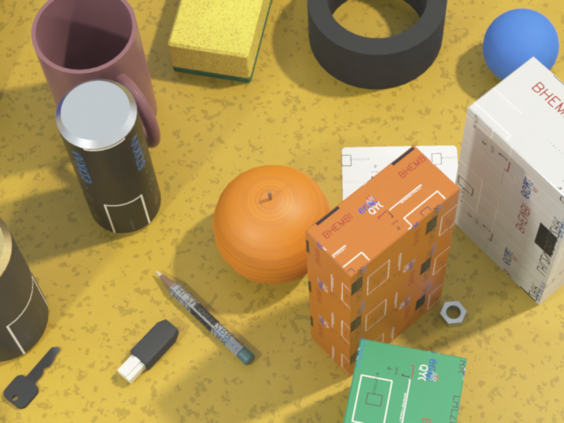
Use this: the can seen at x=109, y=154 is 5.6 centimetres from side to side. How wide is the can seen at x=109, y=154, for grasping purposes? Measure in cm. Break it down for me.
Physical size: about 5.6 cm (from the question)
There's nothing to calculate: the width is 5.6 cm.
